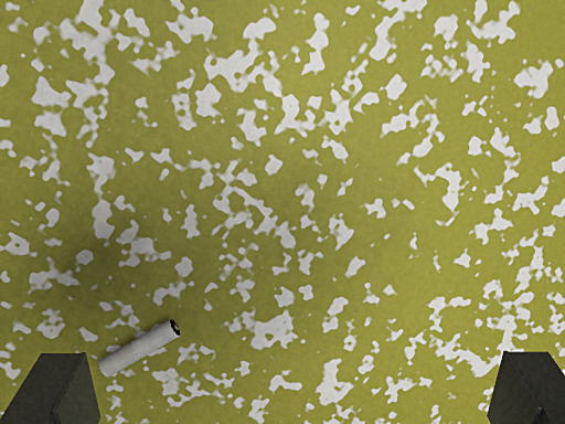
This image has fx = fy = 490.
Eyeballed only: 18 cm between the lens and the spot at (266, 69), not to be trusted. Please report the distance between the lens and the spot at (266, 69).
Around 23.5 cm.
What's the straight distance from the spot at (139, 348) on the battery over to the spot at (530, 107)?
Around 24.5 cm.
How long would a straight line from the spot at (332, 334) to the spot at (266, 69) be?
Around 15.3 cm.
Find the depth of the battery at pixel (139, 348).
Around 25.6 cm.
